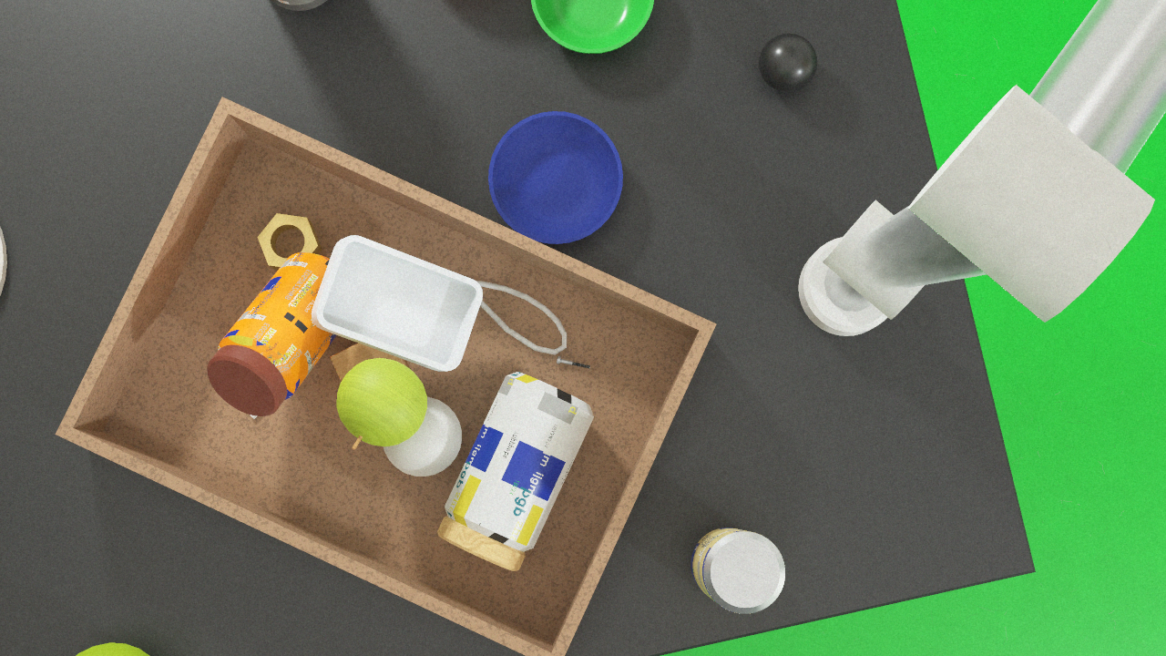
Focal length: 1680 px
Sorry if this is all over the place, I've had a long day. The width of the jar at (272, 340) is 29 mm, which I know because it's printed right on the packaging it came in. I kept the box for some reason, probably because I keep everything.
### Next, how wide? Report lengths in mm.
29 mm wide.

